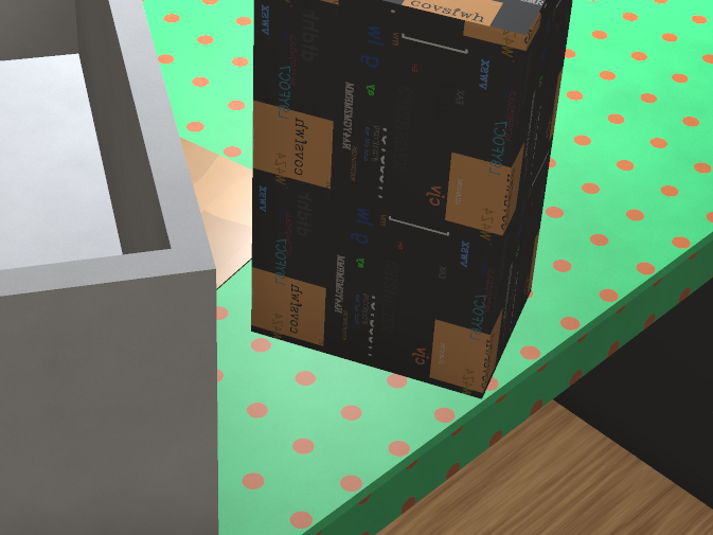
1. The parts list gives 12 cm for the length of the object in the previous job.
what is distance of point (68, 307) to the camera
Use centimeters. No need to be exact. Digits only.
50
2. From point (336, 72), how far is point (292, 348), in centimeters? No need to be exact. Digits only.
13
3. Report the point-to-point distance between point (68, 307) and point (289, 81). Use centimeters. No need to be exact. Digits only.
12
